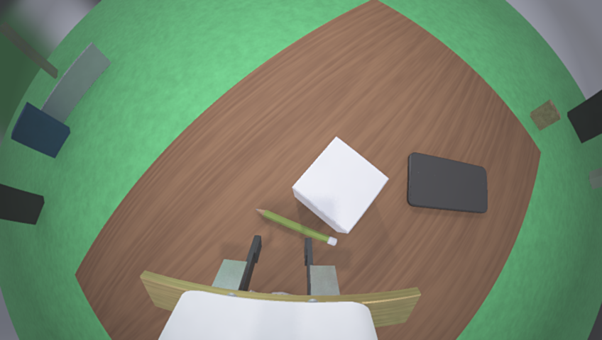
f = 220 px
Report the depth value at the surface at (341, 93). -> 28.3 cm.
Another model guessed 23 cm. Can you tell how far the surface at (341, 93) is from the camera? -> 28.3 cm.
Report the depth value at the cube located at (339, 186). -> 18.7 cm.
